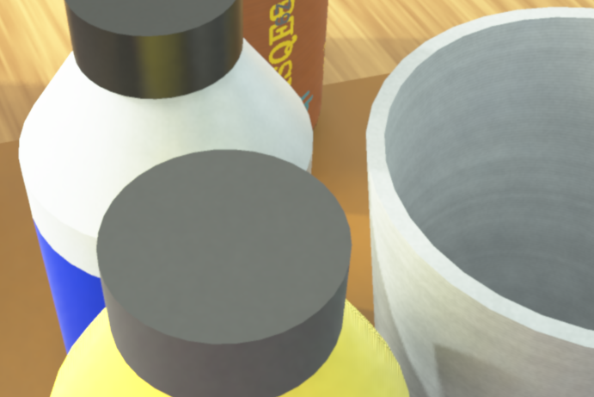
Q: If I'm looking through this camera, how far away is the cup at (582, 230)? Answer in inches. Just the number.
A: 8.7
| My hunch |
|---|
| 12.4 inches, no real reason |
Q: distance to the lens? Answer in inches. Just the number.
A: 8.7
